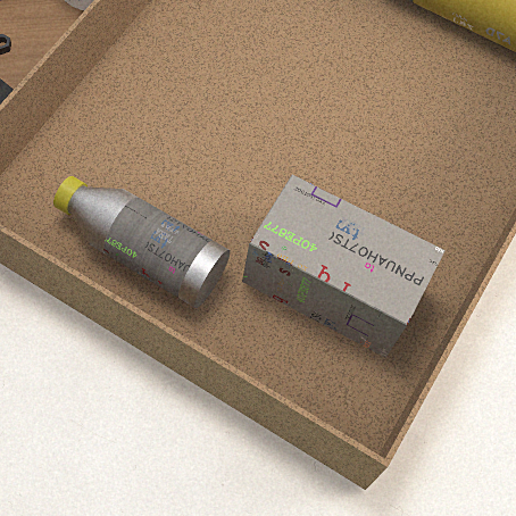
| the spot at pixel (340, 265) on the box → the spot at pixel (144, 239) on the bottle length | 15.2 cm |
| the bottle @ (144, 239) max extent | 15 cm |
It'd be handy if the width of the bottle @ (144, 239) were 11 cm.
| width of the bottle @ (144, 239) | 5.2 cm |
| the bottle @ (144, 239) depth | 69.9 cm |
